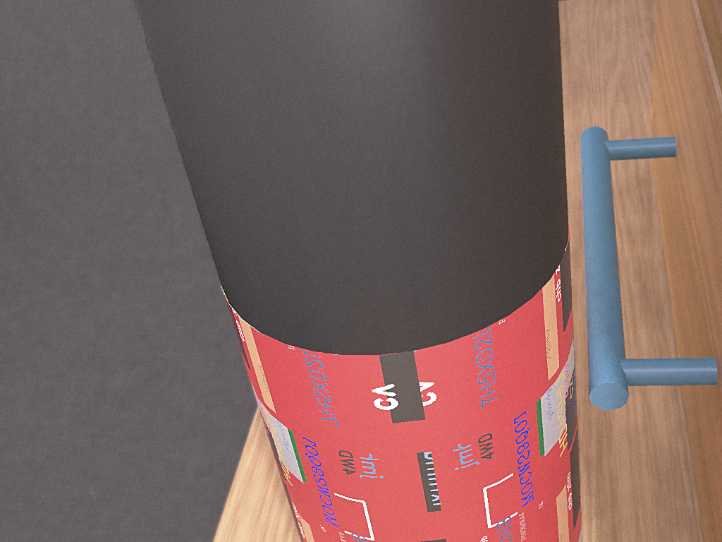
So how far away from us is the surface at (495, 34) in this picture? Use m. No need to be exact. 0.18 m.
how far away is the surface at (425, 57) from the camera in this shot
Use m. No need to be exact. 0.18 m.
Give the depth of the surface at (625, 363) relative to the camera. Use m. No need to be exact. 0.29 m.
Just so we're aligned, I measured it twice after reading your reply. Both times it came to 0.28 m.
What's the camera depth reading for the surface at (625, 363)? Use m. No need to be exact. 0.28 m.
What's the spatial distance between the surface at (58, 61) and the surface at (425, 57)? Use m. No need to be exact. 2.94 m.
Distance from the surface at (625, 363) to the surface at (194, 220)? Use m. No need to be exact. 1.87 m.
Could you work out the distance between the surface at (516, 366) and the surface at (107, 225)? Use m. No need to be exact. 2 m.
